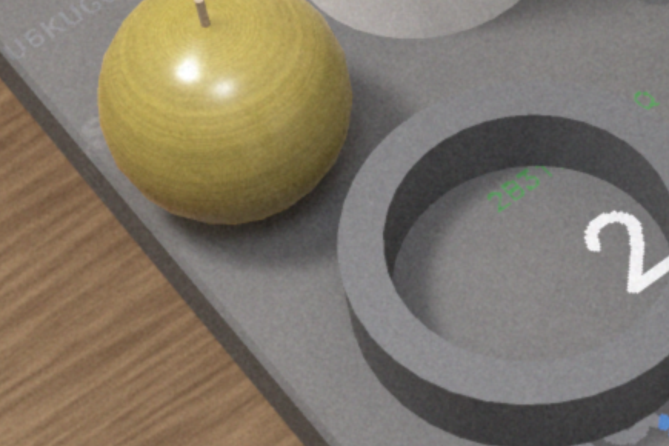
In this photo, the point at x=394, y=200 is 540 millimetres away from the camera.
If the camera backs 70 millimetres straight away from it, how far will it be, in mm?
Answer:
610
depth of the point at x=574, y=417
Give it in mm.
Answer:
506
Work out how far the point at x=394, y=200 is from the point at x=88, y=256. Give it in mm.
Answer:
1180
